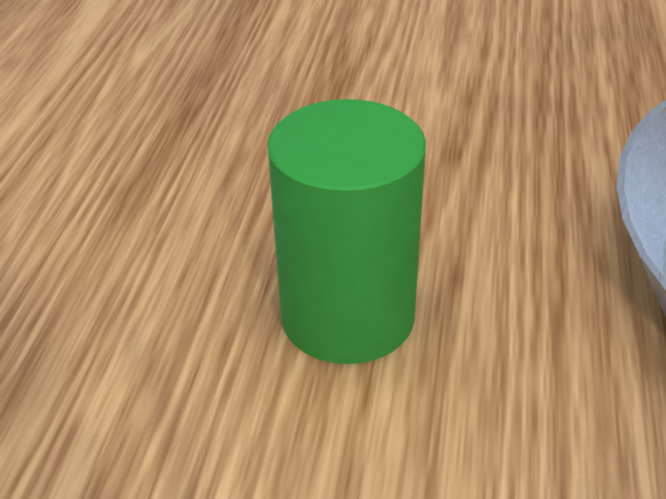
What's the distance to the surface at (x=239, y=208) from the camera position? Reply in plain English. Around 428mm.
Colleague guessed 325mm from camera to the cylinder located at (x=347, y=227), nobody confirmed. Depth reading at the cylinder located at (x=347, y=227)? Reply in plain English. It's roughly 305mm from the lens.
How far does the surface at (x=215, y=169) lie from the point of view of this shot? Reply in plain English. That's 451mm.
